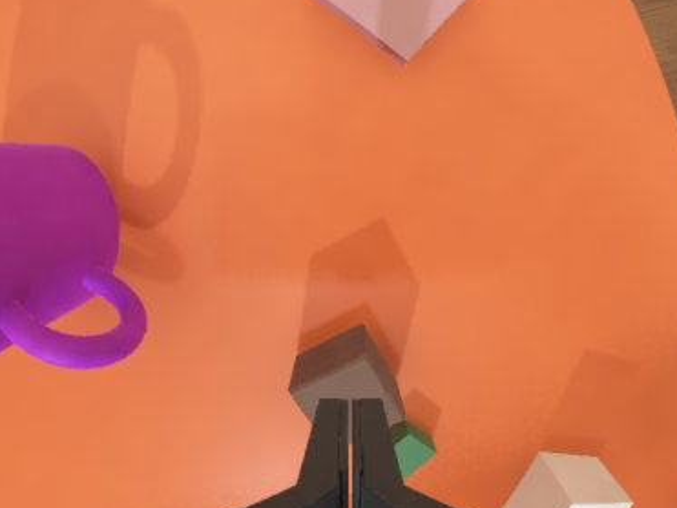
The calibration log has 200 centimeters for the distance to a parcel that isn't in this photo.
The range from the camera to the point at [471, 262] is 16.2 centimeters.
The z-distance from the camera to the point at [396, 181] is 15.6 centimeters.
